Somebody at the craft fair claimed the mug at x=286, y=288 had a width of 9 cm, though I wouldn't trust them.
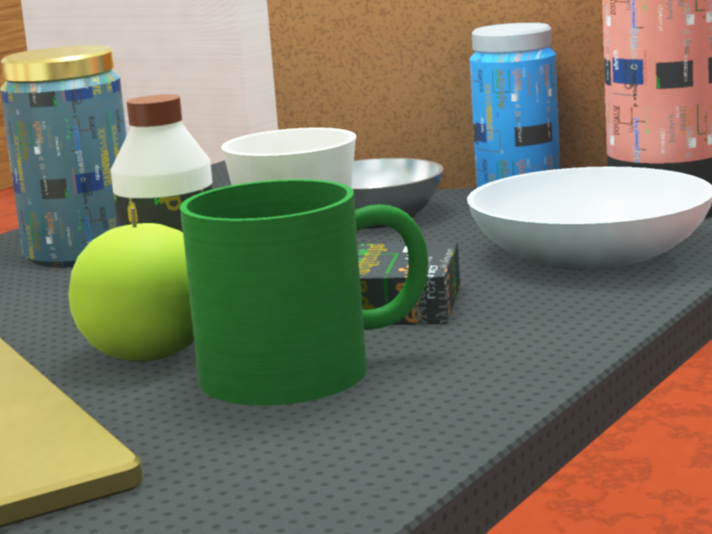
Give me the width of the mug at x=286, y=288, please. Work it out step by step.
Distance ≈ 67.9 cm
Edge pixels: (190, 301), (426, 276)
Size in pixels = √((426 - 190)² + (301 - 276)²) = 237 px
Focal length ≈ 1400 px
Physical size = distance × size in pixels / focal length = 67.9 × 237 / 1400 = 11.5 cm
